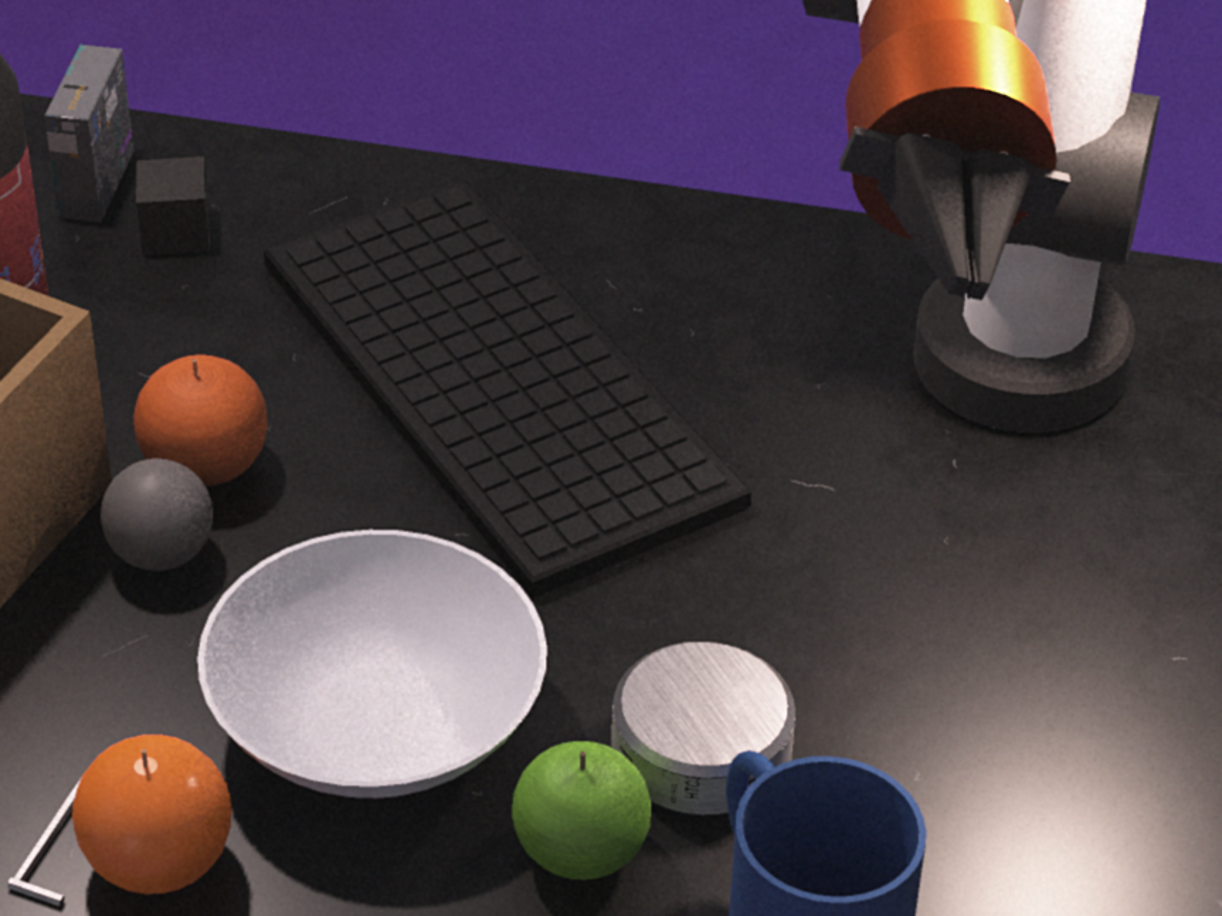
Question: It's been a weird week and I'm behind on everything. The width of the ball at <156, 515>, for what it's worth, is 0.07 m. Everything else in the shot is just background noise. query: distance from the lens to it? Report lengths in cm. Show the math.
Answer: Physical span = 7.0 cm, as given
Endpoints: (107, 539), (206, 490)
Apparent span = √((206 − 107)² + (539 − 490)²) = 110 px
Focal length ≈ 3010 px
Distance = focal length × physical span / apparent span = 3010 × 7.0 / 110 = 191.5 cm
